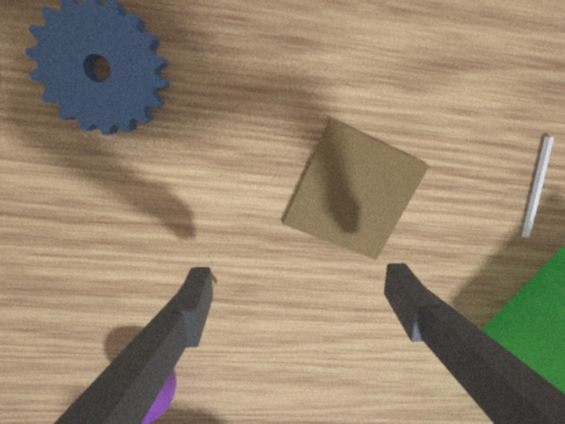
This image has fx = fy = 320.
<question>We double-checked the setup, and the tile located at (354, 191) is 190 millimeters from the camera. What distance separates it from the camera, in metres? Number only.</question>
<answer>0.19</answer>
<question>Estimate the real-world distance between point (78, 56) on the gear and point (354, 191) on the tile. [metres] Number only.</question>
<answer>0.157</answer>
